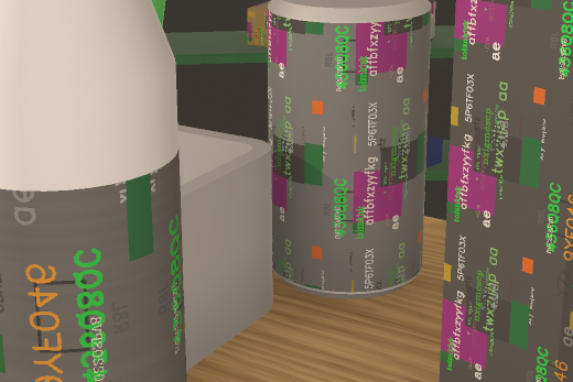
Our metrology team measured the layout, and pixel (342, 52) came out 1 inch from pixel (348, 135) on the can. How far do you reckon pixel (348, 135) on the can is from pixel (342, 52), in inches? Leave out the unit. 1
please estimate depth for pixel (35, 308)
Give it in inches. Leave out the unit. 8
